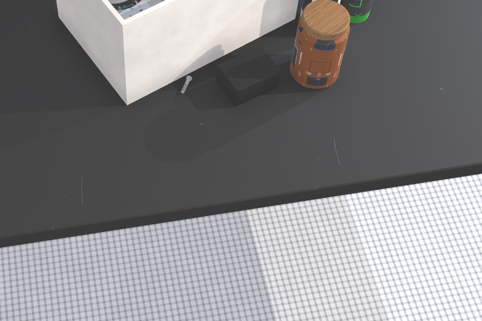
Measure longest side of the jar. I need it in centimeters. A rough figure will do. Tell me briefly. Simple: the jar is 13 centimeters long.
It's 13 centimeters long.

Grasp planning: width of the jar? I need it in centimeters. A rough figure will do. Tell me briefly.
7 centimeters wide.

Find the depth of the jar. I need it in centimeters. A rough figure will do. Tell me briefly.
The camera is 118 centimeters from the jar.

